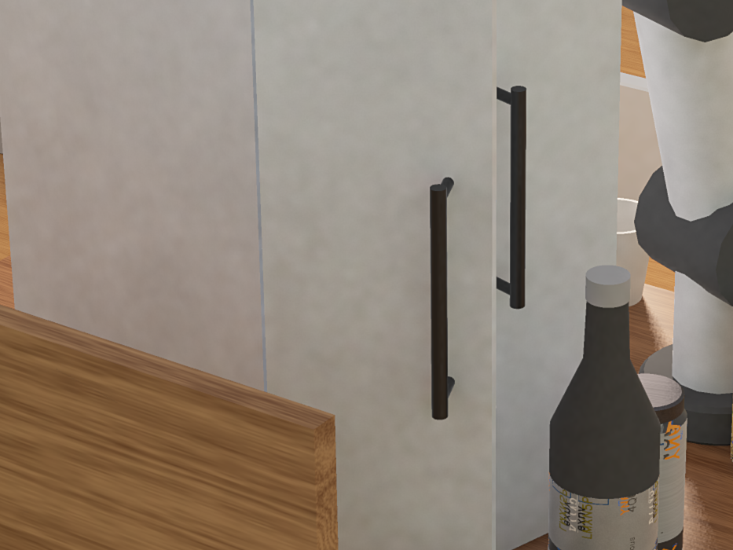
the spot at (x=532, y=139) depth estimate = 217 centimeters
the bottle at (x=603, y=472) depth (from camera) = 207 centimeters
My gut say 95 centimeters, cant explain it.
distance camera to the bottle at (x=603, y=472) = 207 centimeters
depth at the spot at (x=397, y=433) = 208 centimeters
